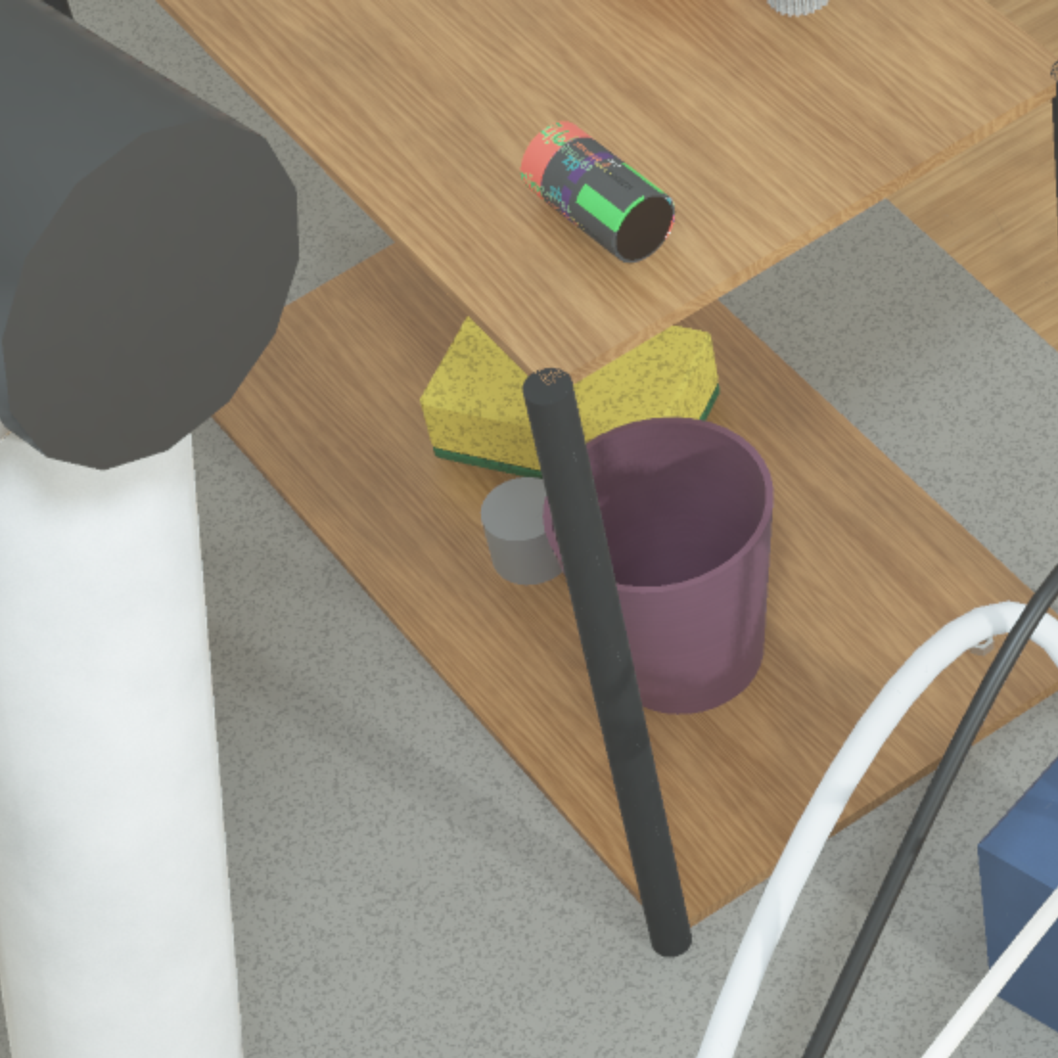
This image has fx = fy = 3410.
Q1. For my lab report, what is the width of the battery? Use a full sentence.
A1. The battery has a width of 25 millimeters.

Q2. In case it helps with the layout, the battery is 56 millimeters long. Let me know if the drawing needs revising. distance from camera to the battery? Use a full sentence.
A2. The camera sees the battery at a depth of 1109 millimeters.

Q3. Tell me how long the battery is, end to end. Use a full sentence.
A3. The longest visible dimension of the battery is 56 millimeters.

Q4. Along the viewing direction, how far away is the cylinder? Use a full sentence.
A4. Seen from the camera, the cylinder lies at a depth of 1440 millimeters.

